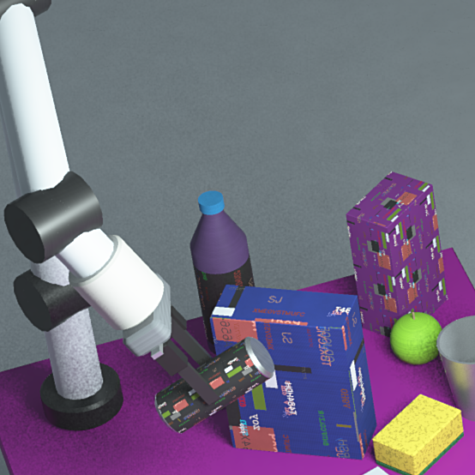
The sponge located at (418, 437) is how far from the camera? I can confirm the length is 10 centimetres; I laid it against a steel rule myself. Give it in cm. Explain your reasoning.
Actual size = 10.0 cm, as given
Edge pixels: (386, 468), (450, 406)
Apparent size = sqrt((450 - 386)^2 + (468 - 406)^2) = 89 px
Focal length: about 4150 px
Depth = focal length * actual size / apparent size = 4150 * 10.0 / 89 = 466.3 cm
